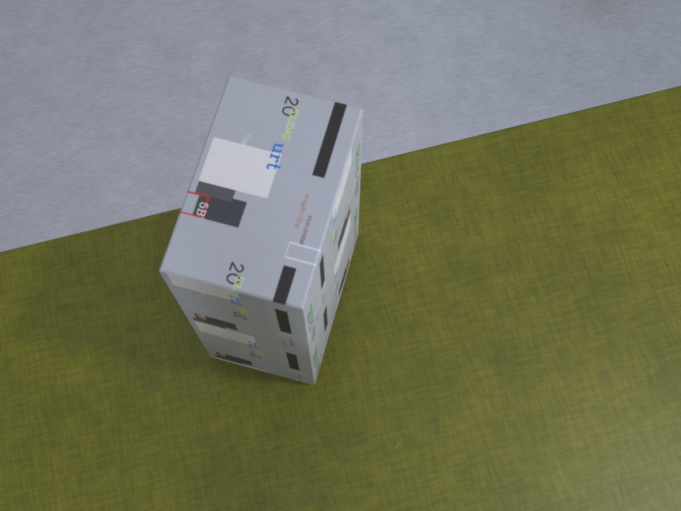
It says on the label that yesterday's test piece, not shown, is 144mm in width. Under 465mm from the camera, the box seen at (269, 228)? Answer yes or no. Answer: Yes.
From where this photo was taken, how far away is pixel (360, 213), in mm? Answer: Around 550mm.
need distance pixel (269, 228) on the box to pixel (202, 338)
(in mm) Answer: Around 120mm.
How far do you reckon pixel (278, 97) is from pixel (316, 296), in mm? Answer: Around 87mm.
